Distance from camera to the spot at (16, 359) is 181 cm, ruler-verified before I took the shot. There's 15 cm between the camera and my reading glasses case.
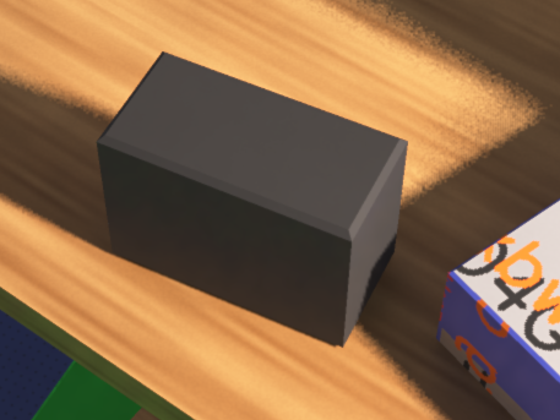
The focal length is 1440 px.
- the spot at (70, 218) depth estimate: 38 cm
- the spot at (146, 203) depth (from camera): 35 cm
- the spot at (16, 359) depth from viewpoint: 181 cm
